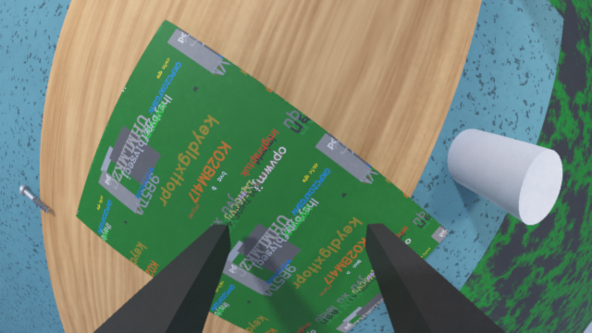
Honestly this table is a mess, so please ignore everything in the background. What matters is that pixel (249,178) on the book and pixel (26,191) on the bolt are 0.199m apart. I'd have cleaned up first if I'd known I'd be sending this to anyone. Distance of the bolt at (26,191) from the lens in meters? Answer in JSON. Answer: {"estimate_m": 0.138}
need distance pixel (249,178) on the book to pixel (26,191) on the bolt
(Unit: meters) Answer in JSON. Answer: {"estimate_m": 0.199}
